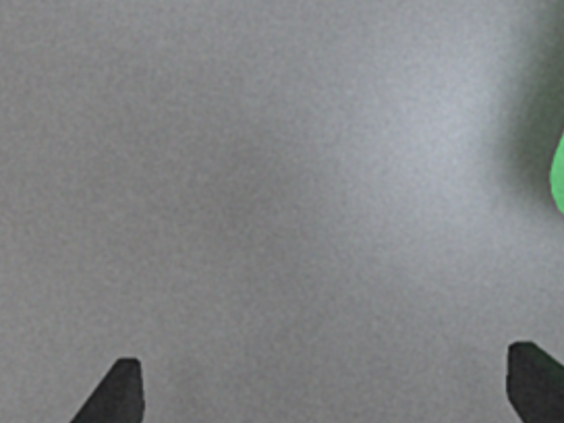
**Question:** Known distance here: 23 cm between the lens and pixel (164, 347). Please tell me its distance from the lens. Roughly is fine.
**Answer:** 23 cm

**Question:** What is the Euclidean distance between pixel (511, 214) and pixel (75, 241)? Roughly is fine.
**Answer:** 14 cm

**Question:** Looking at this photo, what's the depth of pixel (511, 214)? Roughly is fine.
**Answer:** 23 cm

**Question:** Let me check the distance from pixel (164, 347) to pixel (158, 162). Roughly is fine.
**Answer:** 6 cm

